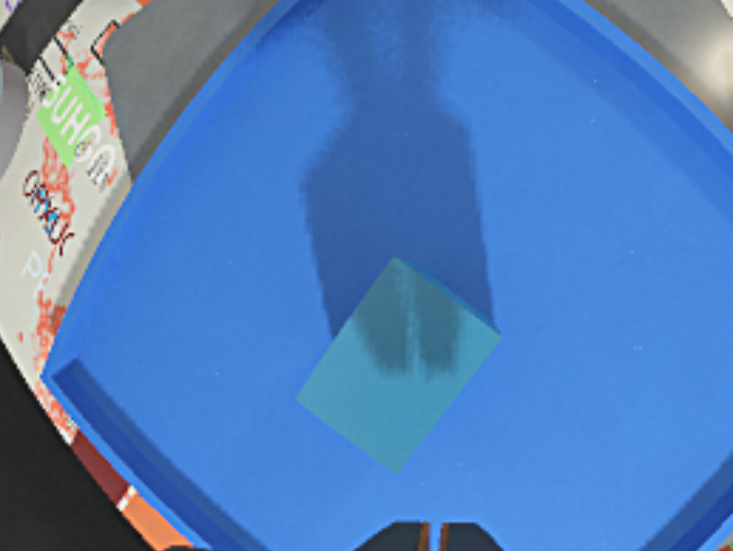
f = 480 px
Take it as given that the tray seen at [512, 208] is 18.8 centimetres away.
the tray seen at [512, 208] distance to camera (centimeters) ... 18.8
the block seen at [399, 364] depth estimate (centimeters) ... 14.3
